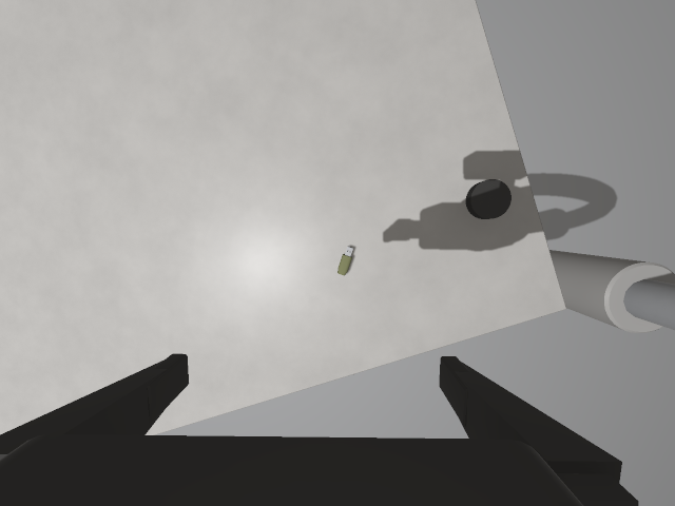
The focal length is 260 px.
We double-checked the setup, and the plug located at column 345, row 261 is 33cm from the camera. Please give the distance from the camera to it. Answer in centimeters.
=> 33 centimetres
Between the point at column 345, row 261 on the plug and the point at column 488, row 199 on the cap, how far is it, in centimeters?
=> About 18.4 centimetres
